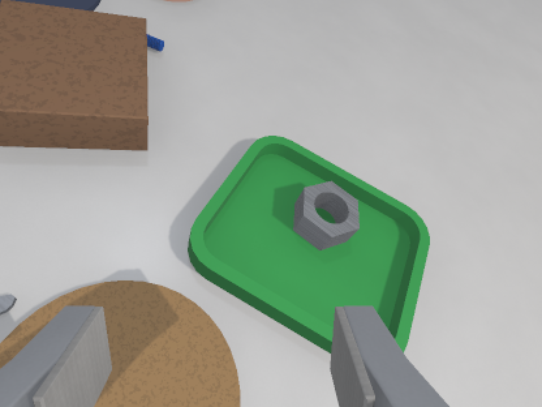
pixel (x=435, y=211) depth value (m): 0.254
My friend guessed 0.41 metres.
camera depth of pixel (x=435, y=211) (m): 0.254
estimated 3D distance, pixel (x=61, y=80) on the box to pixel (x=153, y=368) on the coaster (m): 0.15
